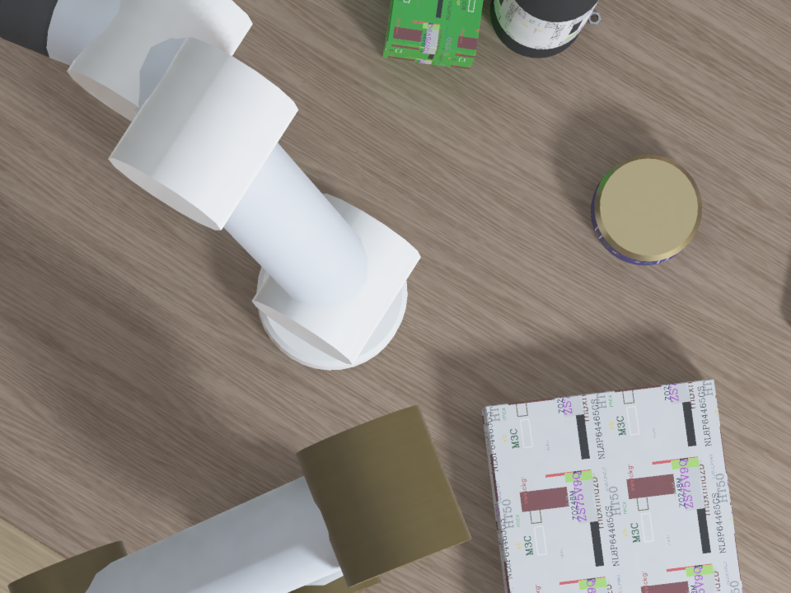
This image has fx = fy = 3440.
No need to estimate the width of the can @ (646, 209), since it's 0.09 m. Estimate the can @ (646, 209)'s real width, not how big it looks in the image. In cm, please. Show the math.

Real size = 9.0 cm (your figure)
So the width is 9.0 cm.
